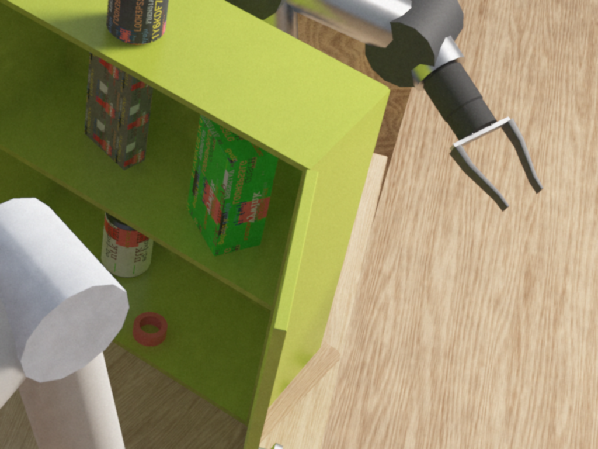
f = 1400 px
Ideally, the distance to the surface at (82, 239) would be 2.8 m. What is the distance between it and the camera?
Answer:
Roughly 2.12 m from the viewpoint.
